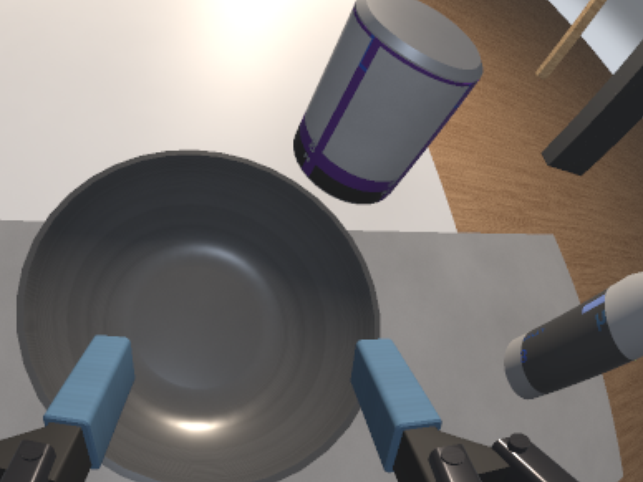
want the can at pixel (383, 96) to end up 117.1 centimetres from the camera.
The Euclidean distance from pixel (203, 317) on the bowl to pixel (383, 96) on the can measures 13.2 centimetres.
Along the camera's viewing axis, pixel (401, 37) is 17 centimetres out.
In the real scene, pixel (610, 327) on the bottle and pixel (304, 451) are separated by 15.8 centimetres, point to point.
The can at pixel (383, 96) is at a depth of 18.8 centimetres.
